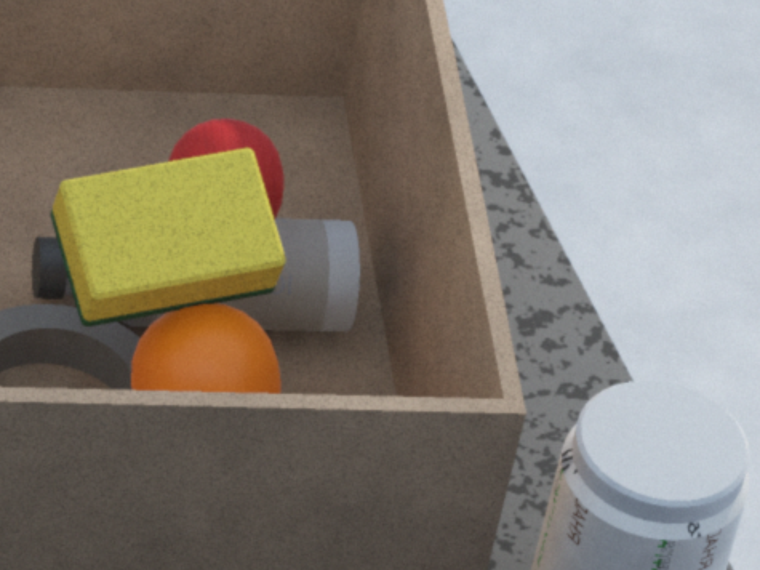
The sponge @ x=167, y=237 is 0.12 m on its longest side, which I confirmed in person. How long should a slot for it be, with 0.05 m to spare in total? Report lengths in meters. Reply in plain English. That would be 0.17 m.
